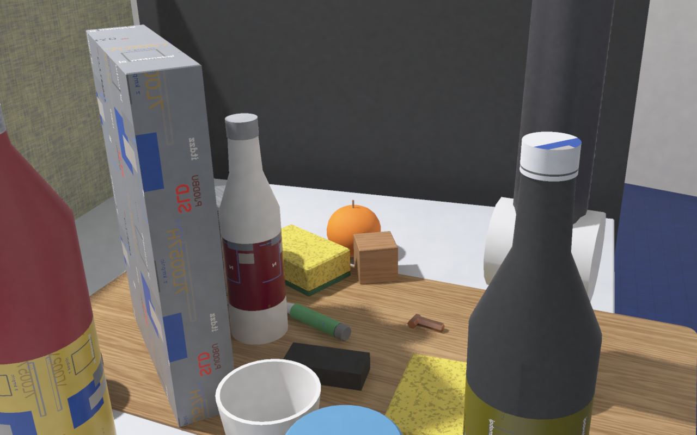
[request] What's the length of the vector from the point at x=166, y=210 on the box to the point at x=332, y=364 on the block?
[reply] Measured in 3D, the distance from the point at x=166, y=210 on the box to the point at x=332, y=364 on the block is 227 millimeters.
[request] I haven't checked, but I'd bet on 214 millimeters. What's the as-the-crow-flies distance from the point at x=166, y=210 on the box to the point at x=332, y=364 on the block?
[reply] A straight line from the point at x=166, y=210 on the box to the point at x=332, y=364 on the block would be 227 millimeters long.
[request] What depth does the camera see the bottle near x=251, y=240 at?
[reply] The distance from the camera to the bottle near x=251, y=240 is 701 millimeters.
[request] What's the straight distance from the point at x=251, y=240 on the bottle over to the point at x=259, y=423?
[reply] Measured in 3D, the distance from the point at x=251, y=240 on the bottle to the point at x=259, y=423 is 234 millimeters.
